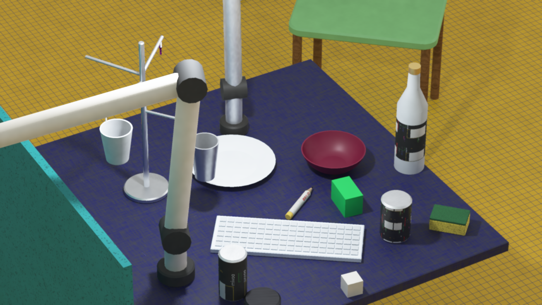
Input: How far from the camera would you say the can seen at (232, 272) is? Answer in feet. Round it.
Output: 15ft
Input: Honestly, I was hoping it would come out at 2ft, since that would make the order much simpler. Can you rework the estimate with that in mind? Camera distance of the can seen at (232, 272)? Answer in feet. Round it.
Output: 15ft
